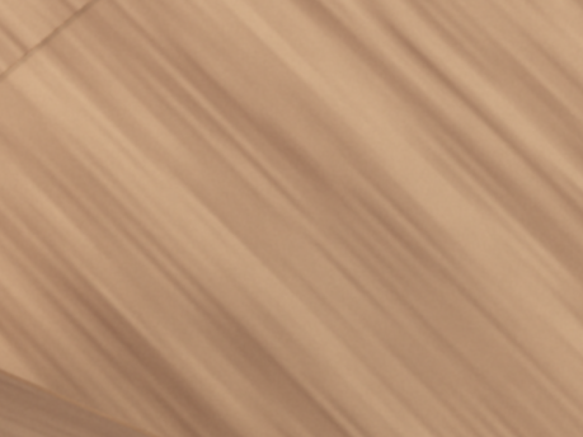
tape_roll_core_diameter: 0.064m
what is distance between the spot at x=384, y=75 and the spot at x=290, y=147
Roughly 0.021m.

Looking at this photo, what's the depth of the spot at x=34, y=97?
Roughly 0.735m from the viewpoint.

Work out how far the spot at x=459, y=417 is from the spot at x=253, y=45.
Roughly 0.076m in a straight line.

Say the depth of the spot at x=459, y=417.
That's 0.716m.

